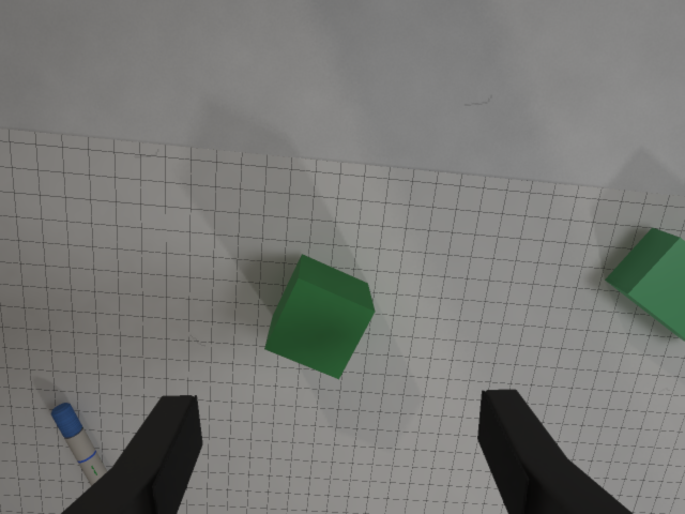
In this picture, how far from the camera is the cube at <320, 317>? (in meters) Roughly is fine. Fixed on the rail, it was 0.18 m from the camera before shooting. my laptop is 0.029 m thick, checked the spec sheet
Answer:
0.18
